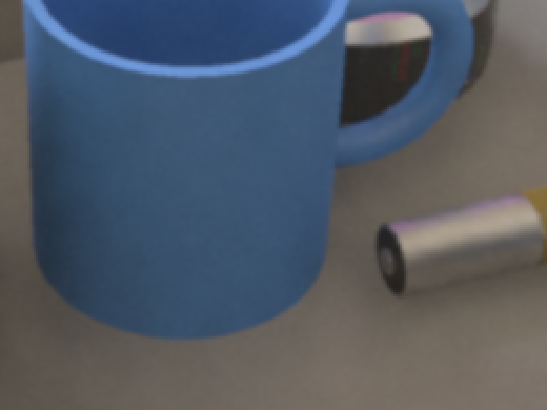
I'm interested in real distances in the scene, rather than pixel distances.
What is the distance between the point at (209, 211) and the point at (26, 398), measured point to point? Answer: 60 millimeters
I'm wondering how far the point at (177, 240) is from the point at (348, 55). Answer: 87 millimeters
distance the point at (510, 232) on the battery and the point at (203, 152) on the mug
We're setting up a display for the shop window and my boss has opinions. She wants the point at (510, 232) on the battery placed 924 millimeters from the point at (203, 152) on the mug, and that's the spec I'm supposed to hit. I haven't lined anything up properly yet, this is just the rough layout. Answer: 87 millimeters
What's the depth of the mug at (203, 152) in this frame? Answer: 423 millimeters
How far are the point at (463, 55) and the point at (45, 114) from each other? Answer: 105 millimeters
